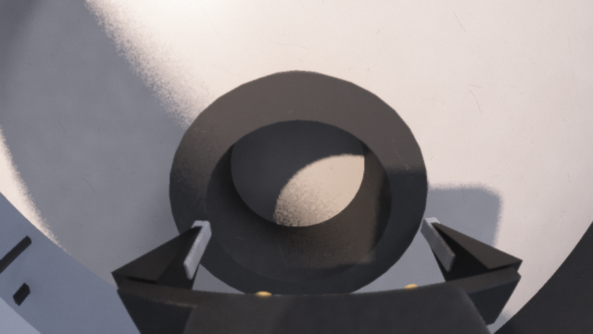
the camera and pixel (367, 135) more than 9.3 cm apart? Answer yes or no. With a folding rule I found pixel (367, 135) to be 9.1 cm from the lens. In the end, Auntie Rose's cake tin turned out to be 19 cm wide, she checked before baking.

No.

